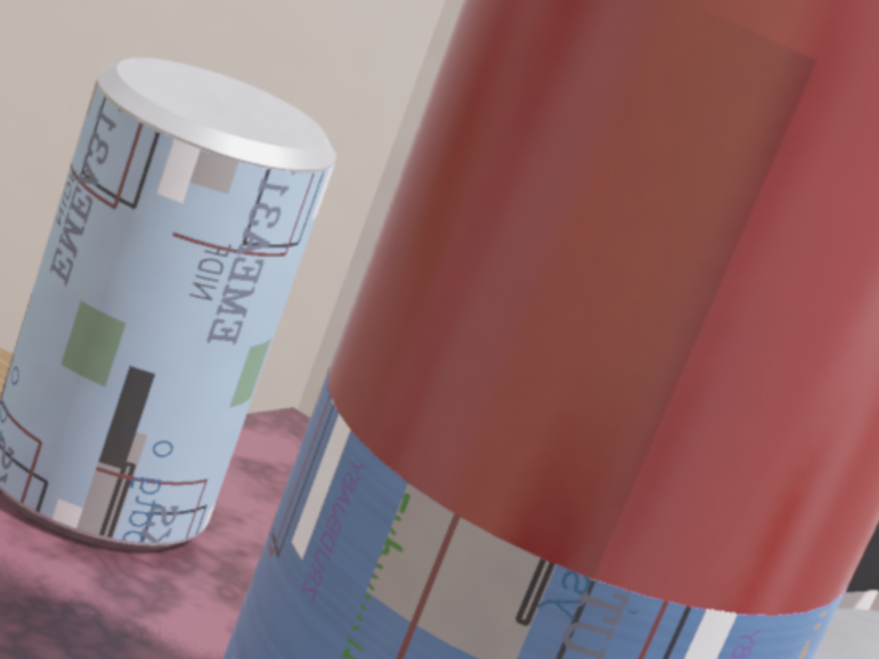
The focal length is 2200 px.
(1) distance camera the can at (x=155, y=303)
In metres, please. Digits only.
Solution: 0.576
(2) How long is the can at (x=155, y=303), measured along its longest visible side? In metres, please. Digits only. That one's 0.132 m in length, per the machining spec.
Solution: 0.132
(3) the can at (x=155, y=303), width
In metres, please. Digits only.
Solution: 0.064
